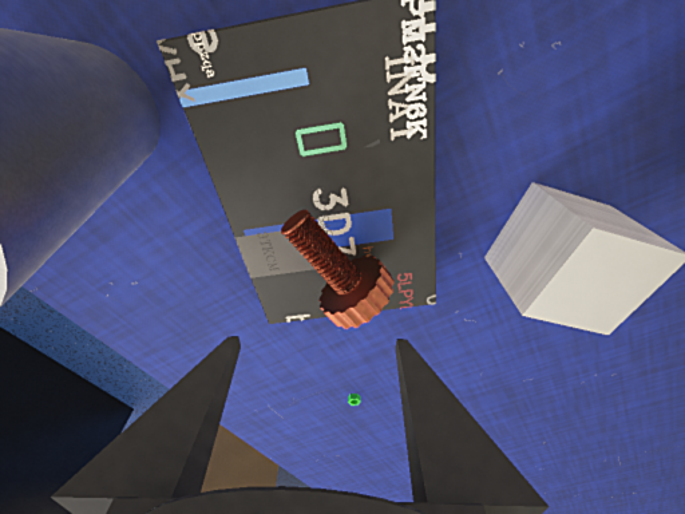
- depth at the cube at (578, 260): 14.6 cm
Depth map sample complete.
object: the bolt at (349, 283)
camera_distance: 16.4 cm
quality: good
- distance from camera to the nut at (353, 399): 29.6 cm
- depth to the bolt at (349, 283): 16.4 cm
